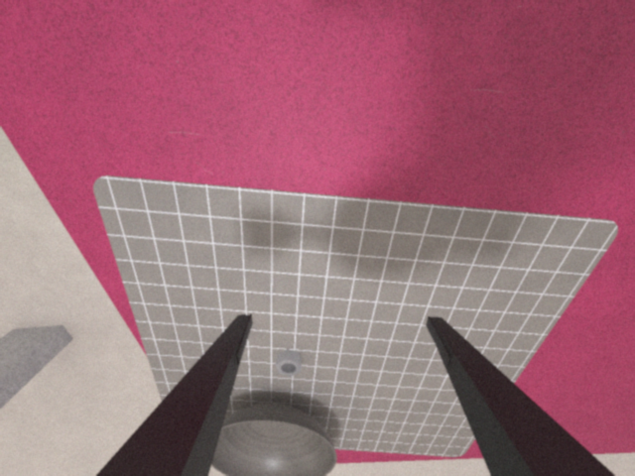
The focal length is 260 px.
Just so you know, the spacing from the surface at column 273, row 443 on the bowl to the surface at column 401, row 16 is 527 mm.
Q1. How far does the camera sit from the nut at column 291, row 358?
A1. That's 305 mm.

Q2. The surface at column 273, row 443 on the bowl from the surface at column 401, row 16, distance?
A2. You said it's 527 mm.

